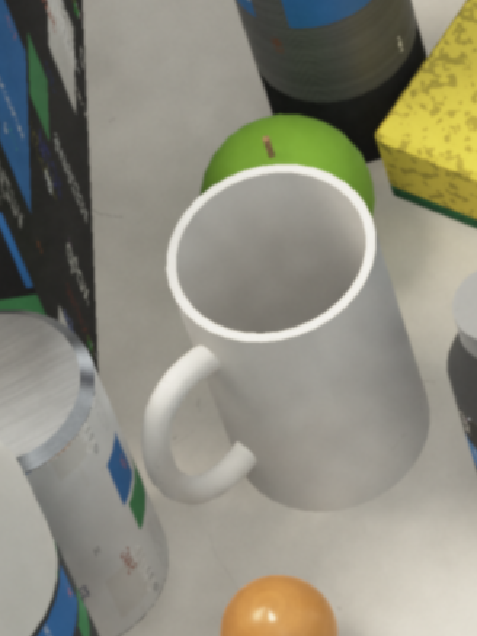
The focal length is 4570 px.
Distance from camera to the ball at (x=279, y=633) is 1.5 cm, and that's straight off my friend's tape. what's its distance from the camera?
That 1.5 cm doesn't fit this picture. I'd estimate 1.5 m.
